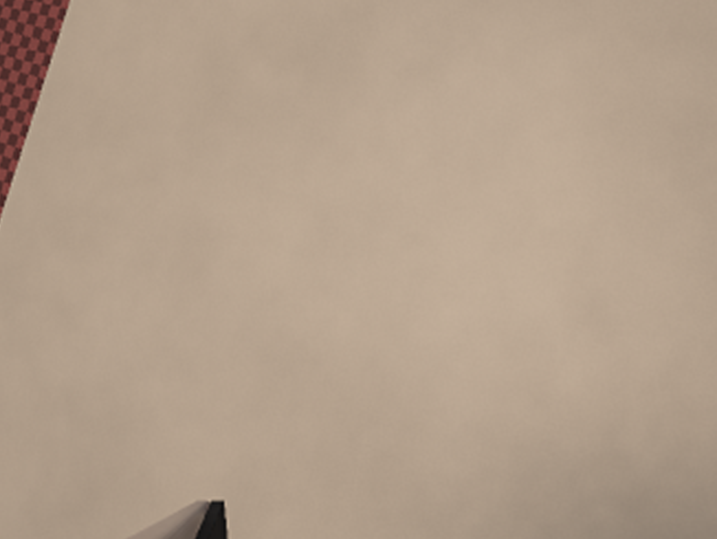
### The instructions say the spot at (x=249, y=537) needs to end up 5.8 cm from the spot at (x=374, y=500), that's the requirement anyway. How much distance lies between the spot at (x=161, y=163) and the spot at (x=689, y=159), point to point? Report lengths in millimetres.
Around 184 millimetres.

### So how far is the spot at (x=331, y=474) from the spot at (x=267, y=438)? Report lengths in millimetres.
Around 26 millimetres.

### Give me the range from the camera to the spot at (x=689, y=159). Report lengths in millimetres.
Around 239 millimetres.

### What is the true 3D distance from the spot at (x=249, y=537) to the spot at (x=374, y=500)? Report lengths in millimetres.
Around 47 millimetres.

